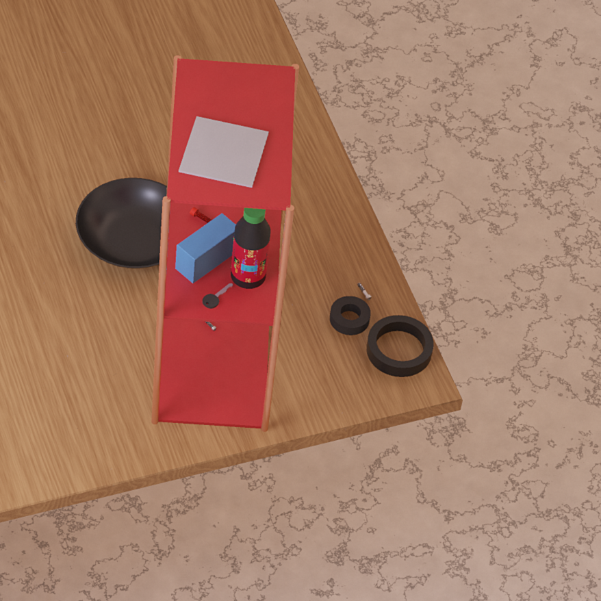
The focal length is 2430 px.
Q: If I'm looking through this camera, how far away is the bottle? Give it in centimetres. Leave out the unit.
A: 342
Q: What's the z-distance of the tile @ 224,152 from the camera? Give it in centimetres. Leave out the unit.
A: 330
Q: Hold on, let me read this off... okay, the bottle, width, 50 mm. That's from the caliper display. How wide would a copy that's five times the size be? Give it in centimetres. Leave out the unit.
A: 25
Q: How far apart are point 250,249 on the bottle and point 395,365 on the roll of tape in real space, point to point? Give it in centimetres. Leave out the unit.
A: 41
